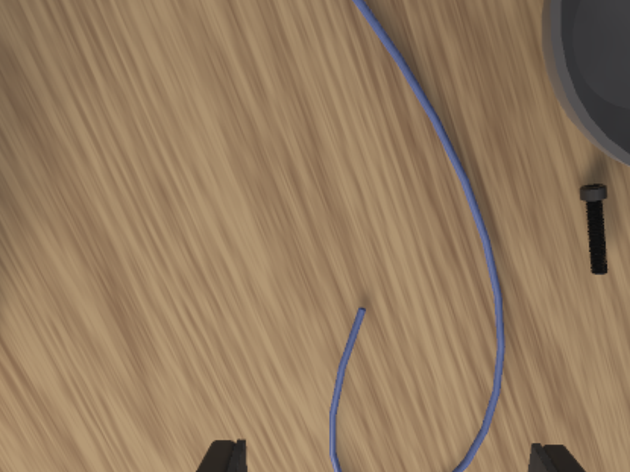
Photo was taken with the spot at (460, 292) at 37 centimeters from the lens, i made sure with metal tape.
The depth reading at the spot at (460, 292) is 37 centimeters.
